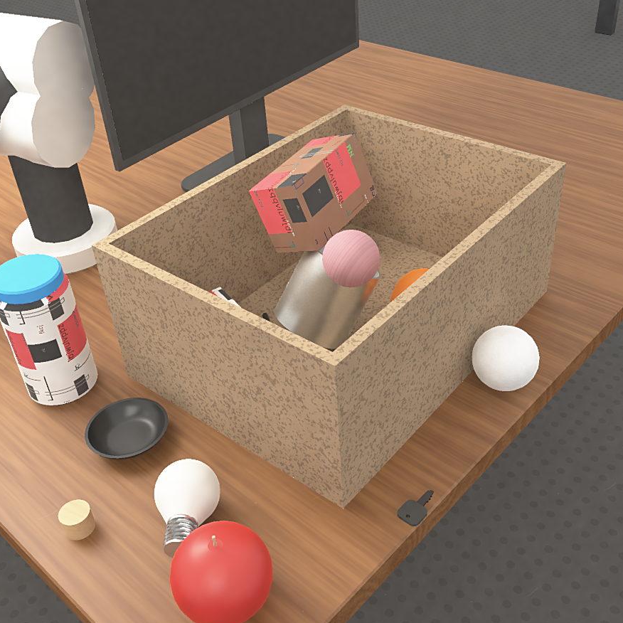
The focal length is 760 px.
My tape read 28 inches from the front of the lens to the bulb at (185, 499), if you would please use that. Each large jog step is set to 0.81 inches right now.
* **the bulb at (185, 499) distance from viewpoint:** 28 inches.
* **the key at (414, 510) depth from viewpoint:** 29.3 inches.
